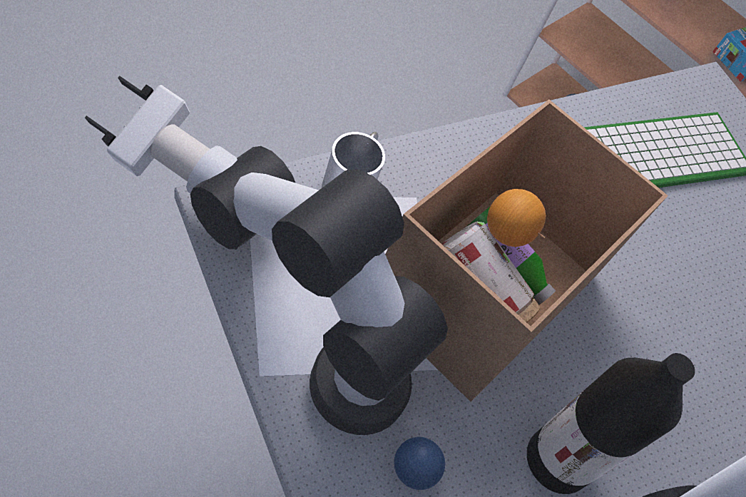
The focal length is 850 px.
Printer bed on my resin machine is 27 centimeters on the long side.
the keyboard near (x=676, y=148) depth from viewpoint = 143.5 centimeters
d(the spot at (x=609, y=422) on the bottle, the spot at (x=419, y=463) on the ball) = 22.9 centimeters
